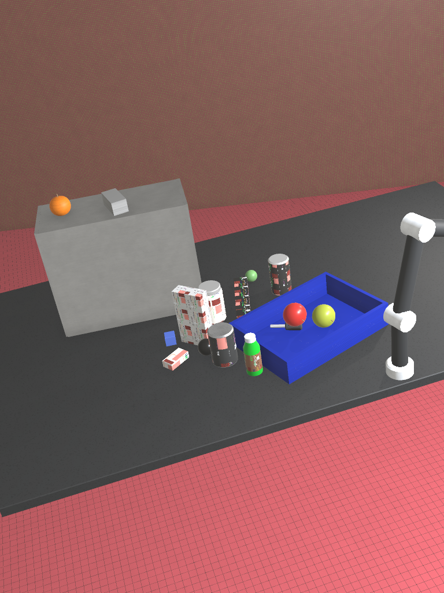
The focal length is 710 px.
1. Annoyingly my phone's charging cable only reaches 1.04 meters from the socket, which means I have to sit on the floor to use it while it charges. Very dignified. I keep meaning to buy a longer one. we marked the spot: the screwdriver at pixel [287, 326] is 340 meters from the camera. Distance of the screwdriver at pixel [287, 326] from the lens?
It looks closer to 2.08 meters, so I'd double-check that 340 meters.
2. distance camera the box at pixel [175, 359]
Approx. 2.02 meters
